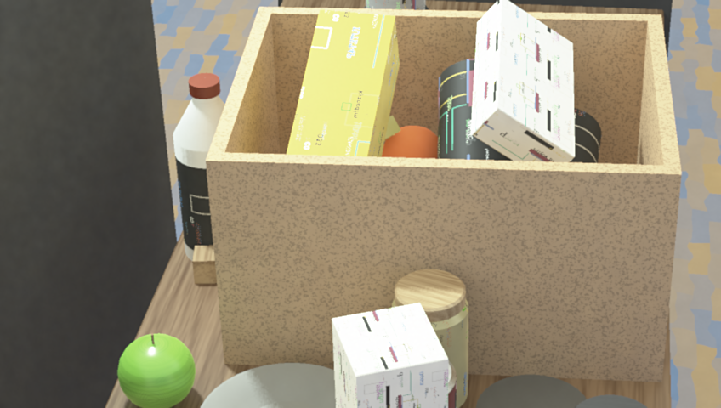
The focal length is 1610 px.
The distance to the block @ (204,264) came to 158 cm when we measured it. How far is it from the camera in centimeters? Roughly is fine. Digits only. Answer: 158
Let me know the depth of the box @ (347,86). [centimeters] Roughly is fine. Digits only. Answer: 144
